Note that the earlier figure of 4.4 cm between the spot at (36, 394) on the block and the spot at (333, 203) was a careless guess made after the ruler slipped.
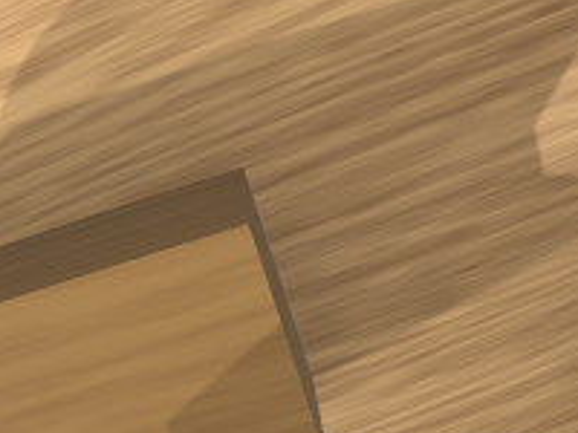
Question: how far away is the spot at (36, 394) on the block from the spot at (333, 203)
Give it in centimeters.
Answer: 5.2 cm.

